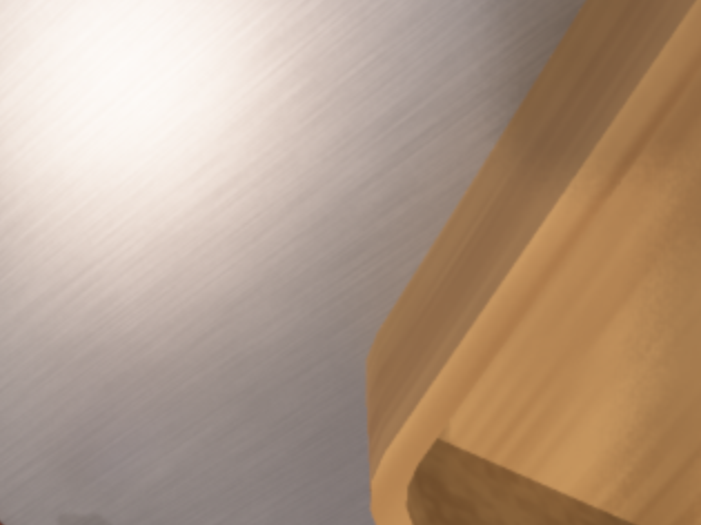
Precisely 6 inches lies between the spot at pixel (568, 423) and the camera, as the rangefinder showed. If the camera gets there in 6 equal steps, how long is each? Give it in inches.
1 inch.

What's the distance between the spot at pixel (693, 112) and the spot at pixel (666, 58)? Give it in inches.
1.4 inches.

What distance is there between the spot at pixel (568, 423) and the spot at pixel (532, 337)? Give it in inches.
0.7 inches.

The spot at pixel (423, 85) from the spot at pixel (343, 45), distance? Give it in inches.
0.5 inches.

